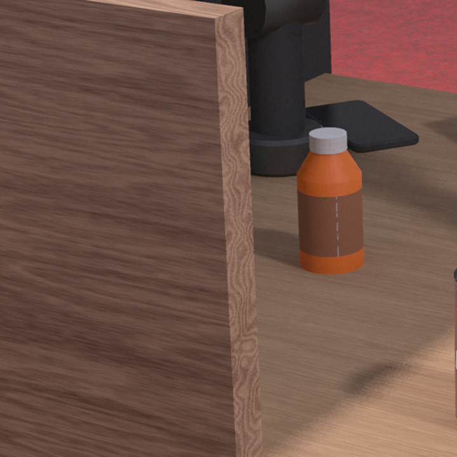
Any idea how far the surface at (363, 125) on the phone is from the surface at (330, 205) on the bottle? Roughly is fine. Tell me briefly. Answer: Approximately 0.4 m.
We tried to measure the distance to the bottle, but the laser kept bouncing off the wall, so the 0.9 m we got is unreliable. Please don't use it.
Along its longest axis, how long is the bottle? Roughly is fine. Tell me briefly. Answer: Maybe 0.1 m.
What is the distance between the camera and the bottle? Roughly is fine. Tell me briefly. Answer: 1.7 m, roughly.
